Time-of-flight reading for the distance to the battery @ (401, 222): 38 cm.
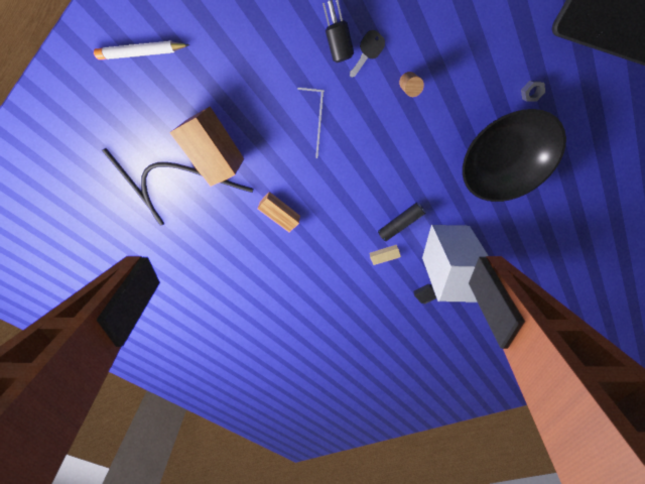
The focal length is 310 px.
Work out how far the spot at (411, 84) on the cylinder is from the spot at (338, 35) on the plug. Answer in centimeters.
7.6

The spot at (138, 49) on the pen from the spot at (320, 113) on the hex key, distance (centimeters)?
17.6

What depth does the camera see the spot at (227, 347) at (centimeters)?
57.8

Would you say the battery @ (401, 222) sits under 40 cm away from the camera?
yes

